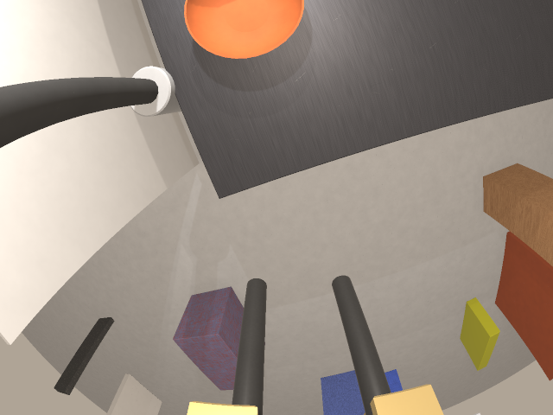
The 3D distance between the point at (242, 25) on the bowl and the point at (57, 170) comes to 500 mm.
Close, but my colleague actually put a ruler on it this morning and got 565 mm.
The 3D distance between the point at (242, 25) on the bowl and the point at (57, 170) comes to 565 mm.
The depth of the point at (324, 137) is 486 mm.
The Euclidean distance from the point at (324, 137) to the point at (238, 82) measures 191 mm.
